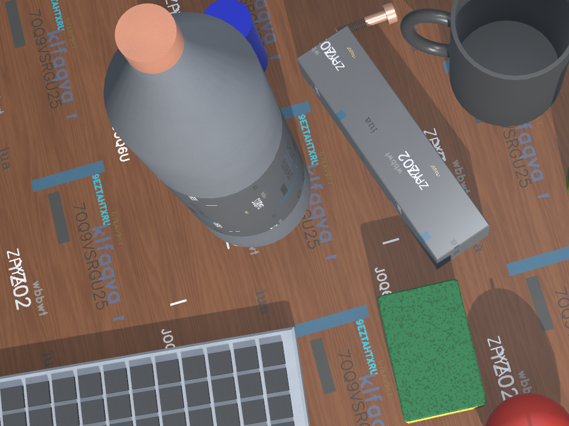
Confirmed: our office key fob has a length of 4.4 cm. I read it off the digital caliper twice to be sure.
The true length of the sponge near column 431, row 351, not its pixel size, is 9 cm.
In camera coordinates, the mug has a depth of 84 cm.
